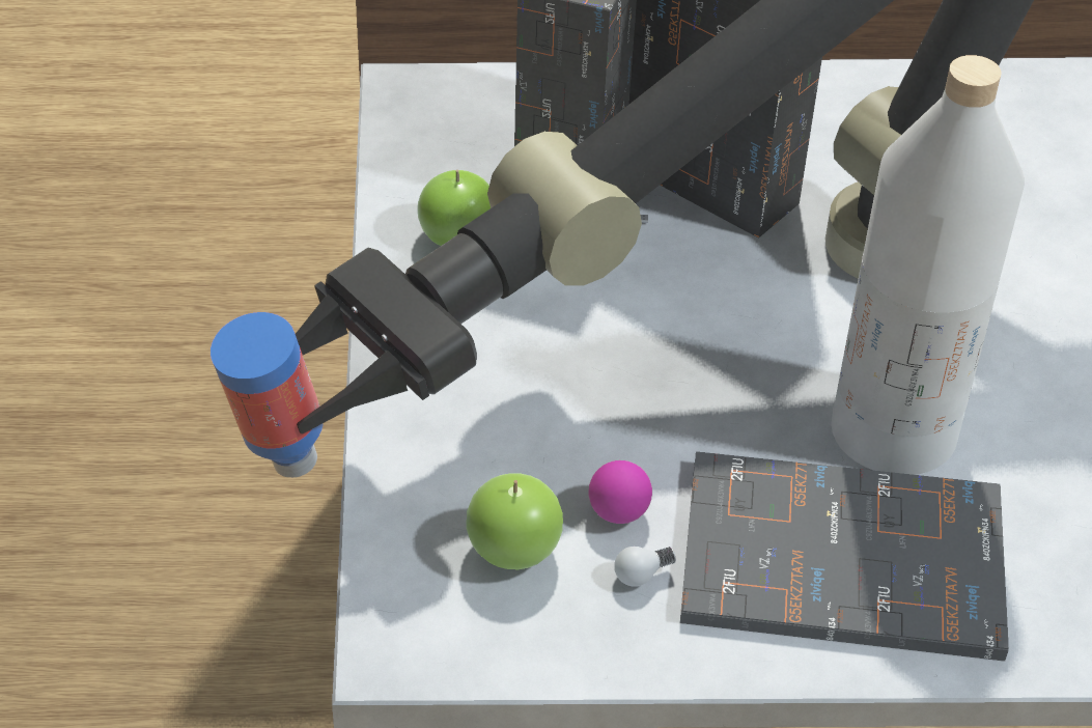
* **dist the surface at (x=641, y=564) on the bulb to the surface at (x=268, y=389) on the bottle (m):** 0.3
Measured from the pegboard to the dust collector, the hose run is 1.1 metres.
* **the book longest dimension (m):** 0.2
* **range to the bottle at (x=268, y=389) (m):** 1.2
